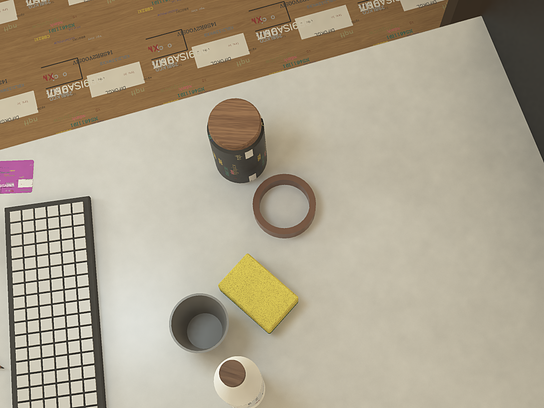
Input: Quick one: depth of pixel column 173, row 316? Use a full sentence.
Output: The distance between the lens and pixel column 173, row 316 is 110.8 cm.
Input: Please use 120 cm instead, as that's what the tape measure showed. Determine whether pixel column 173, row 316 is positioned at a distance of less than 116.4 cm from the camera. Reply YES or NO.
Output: NO
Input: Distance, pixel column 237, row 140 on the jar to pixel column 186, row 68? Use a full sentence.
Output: Between pixel column 237, row 140 on the jar and pixel column 186, row 68, the distance is 137.6 cm.
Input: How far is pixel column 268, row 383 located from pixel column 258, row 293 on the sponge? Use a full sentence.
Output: As the crow flies, pixel column 258, row 293 on the sponge to pixel column 268, row 383 is 13.9 cm.
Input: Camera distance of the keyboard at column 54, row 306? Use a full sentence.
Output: The distance between the lens and the keyboard at column 54, row 306 is 126.9 cm.
